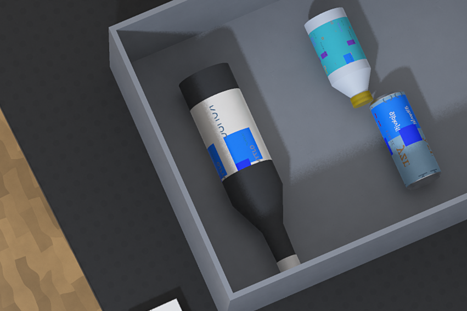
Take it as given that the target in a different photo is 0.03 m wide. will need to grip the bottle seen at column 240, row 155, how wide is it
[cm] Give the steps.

Distance from the camera ≈ 345.4 cm
Endpoints: (221, 180), (270, 158)
Span in the image = √((270 - 221)² + (180 - 158)²) = 54 px
Focal length ≈ 2500 px
Physical span = distance from the camera × span in the image / focal length = 345.4 × 54 / 2500 = 7.5 cm
